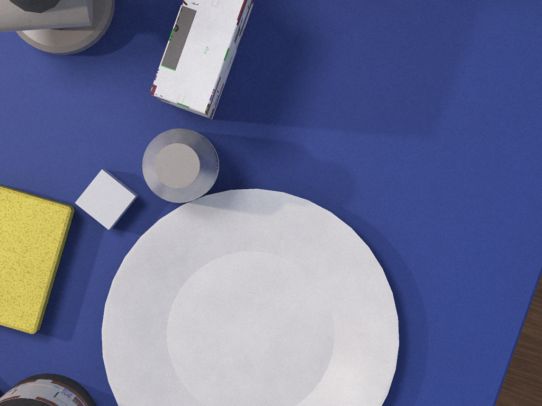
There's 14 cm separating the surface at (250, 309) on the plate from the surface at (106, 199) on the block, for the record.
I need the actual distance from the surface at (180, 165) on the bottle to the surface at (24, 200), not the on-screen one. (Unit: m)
It comes to 0.15 m.
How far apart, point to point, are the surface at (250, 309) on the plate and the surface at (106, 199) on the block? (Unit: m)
0.14 m
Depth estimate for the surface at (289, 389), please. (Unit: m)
The depth is 1.51 m.
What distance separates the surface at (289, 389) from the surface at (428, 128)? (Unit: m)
I get 0.23 m.
